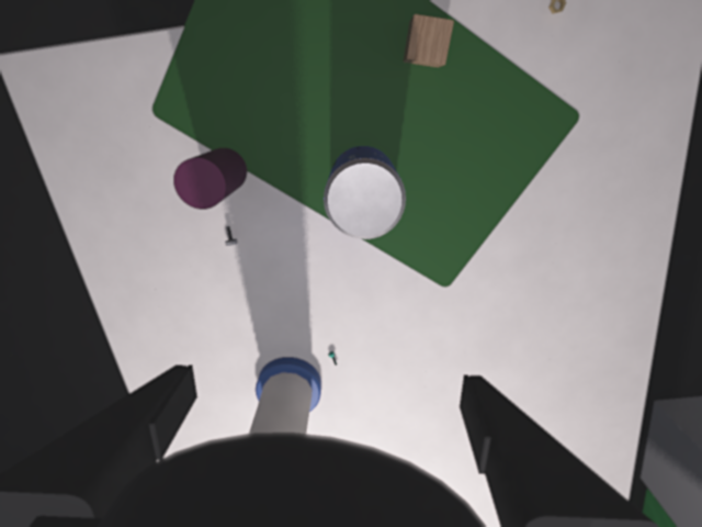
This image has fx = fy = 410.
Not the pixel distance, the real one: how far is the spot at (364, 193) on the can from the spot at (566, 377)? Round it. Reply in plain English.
Around 41 centimeters.

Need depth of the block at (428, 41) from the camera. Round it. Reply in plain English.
39 centimeters.

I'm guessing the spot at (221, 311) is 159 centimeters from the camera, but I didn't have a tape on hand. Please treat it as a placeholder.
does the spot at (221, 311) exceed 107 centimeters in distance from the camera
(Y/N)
N

